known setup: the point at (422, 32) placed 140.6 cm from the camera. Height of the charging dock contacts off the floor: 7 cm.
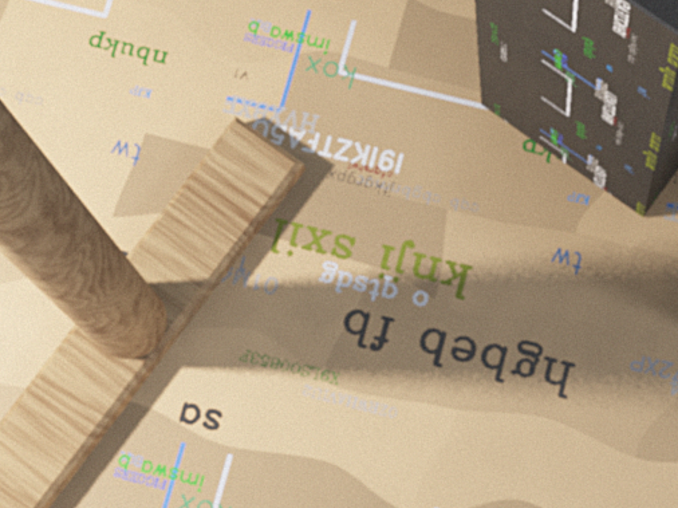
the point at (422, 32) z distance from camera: 140.6 cm
